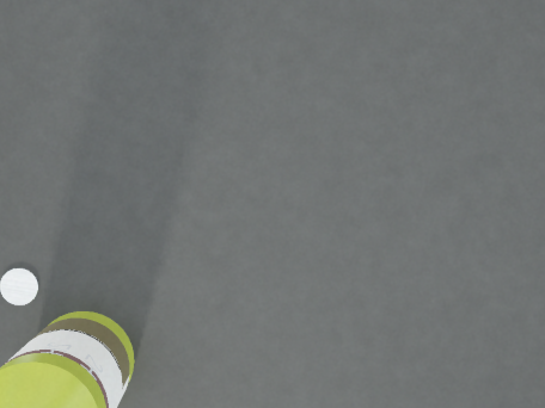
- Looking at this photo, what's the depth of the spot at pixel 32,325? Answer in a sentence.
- The distance between the lens and the spot at pixel 32,325 is 14 inches.
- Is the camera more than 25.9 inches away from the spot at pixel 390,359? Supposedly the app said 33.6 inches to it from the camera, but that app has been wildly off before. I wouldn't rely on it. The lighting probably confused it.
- No.
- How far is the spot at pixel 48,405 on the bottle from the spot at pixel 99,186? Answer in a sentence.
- Measured in 3D, the distance from the spot at pixel 48,405 on the bottle to the spot at pixel 99,186 is 5.3 inches.
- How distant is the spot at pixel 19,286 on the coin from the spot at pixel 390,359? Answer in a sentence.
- Taking depth into account, the spot at pixel 19,286 on the coin and the spot at pixel 390,359 are 8.7 inches apart.
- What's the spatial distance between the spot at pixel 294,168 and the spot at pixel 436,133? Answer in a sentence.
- The segment joining the spot at pixel 294,168 and the spot at pixel 436,133 has a length of 3.4 inches.
